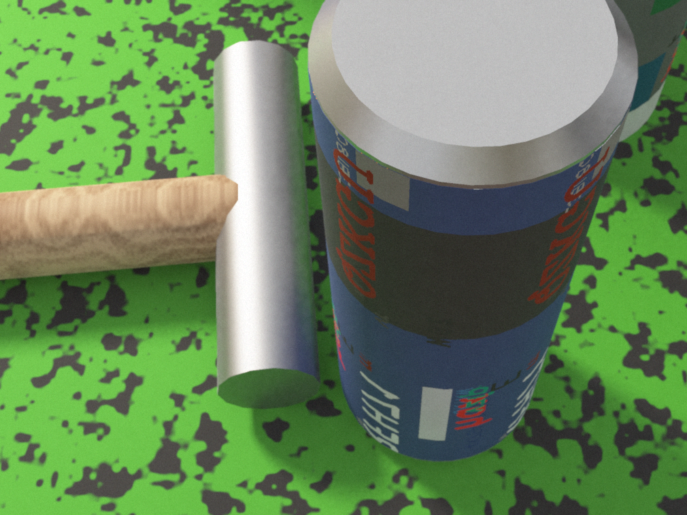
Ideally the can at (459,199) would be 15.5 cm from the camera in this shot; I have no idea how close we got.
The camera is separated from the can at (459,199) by 14.4 cm.
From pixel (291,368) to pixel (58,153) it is 12 cm.
